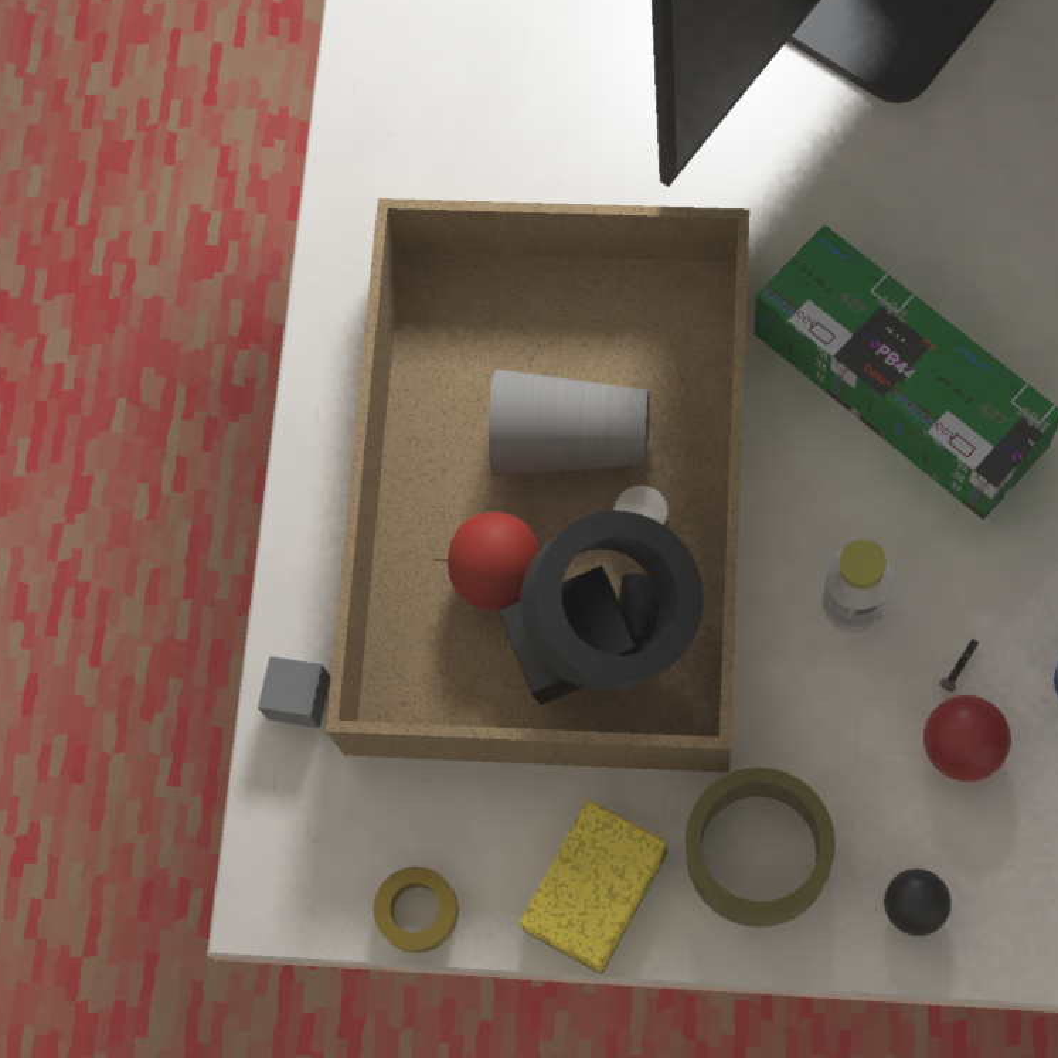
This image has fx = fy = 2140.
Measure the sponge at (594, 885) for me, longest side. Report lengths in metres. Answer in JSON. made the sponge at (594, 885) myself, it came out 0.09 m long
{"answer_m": 0.09}
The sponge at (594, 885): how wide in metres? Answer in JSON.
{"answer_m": 0.06}
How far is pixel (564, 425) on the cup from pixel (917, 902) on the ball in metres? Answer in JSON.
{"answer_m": 0.38}
